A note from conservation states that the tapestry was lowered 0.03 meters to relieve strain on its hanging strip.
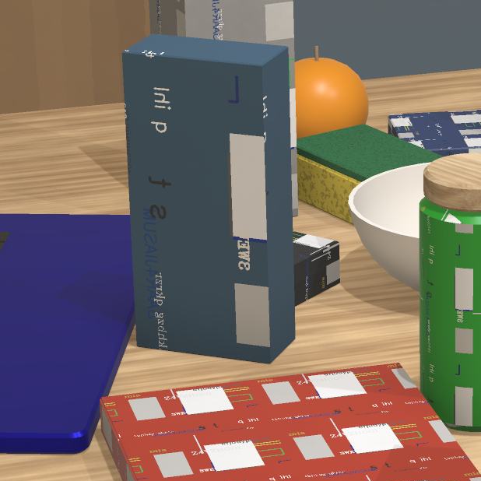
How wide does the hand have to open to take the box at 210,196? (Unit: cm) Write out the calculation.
Depth: about 144.2 cm
Endpoints: (129, 200), (291, 196)
Apparent span = sqrt((291 - 129)^2 + (200 - 196)^2) = 162 px
Focal length: about 2580 px
True span = depth * apparent span / focal length = 144.2 * 162 / 2580 = 9.1 cm
